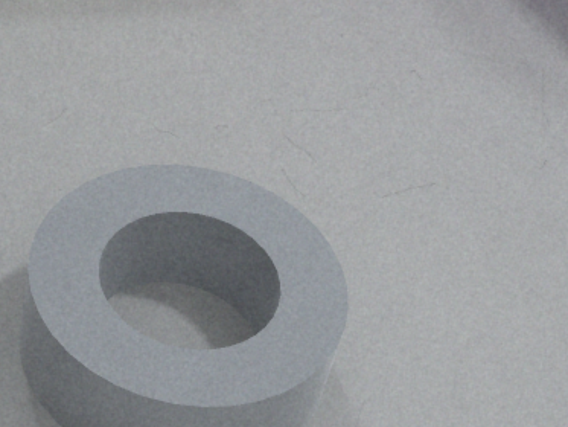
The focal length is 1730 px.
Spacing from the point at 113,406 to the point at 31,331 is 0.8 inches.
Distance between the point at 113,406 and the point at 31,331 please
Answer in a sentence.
The vector from the point at 113,406 to the point at 31,331 has a length of 0.8 inches.
